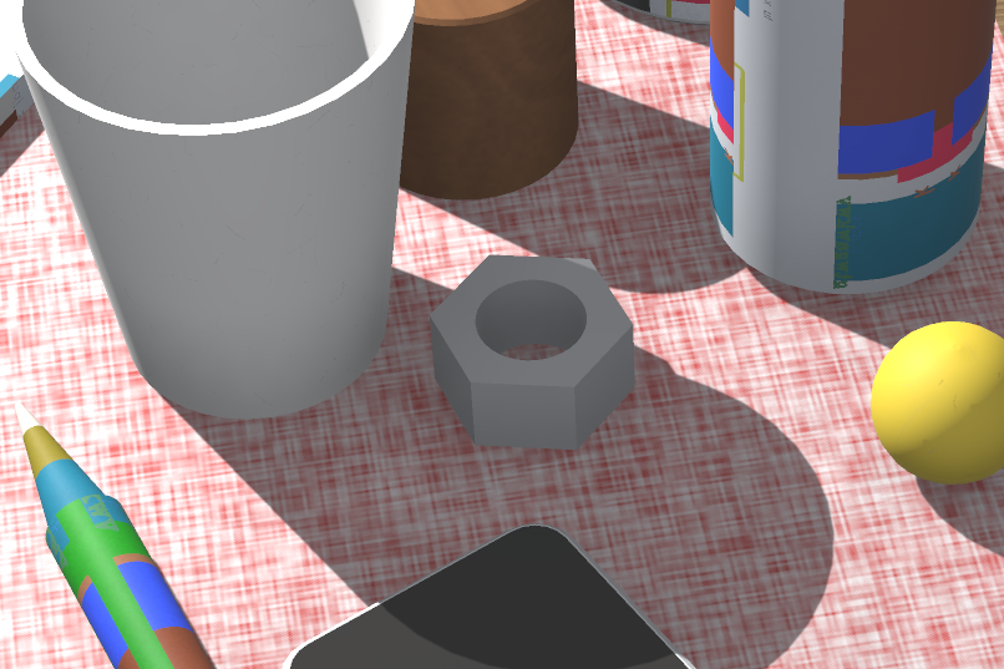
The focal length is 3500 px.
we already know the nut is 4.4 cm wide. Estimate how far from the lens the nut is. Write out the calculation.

True size = 4.4 cm, as given
Edge pixels: (432, 347), (633, 356)
Size in pixels = √((633 - 432)² + (356 - 347)²) = 201 px
Distance from the camera = focal length × true size / size in pixels = 3500 × 4.4 / 201 = 76.6 cm
